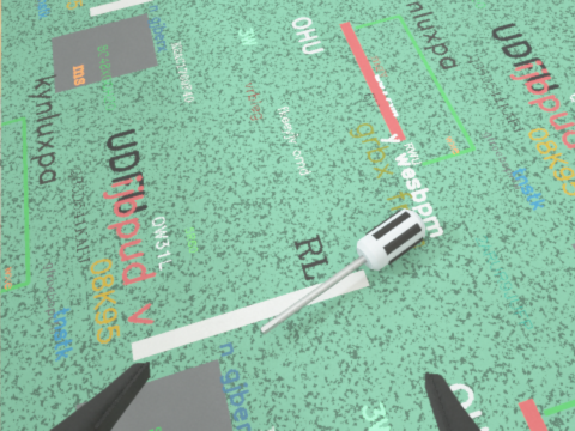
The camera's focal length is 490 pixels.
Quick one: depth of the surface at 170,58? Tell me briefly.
Along the camera's viewing axis, the surface at 170,58 is 40 cm out.
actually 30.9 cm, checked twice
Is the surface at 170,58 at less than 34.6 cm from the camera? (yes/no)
yes
